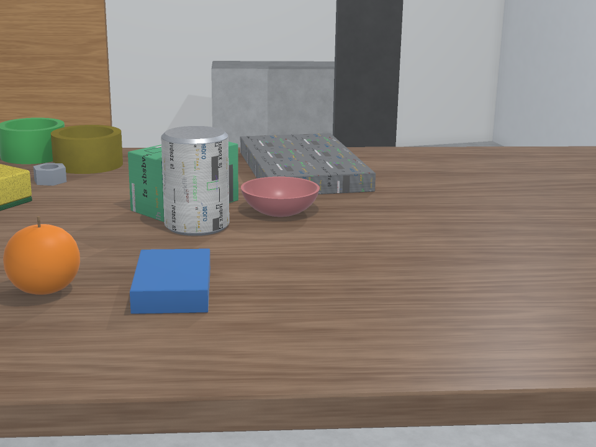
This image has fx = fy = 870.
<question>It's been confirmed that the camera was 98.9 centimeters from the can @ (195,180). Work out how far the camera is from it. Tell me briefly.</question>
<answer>98.9 centimeters from the camera.</answer>
